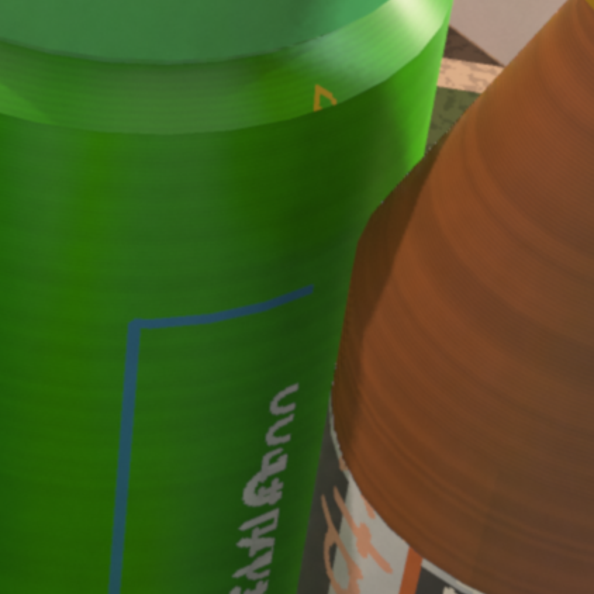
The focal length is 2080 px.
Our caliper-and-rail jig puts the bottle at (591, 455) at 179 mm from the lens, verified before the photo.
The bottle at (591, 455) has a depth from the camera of 179 mm.
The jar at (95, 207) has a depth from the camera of 203 mm.
